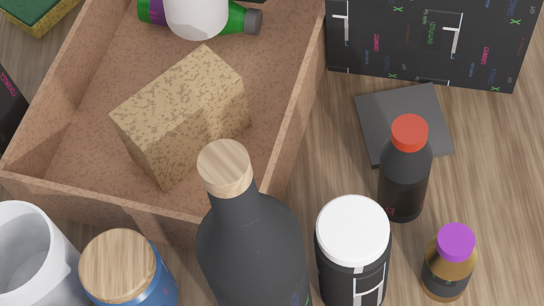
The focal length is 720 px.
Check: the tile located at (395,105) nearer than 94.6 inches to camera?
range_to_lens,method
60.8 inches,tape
Yes
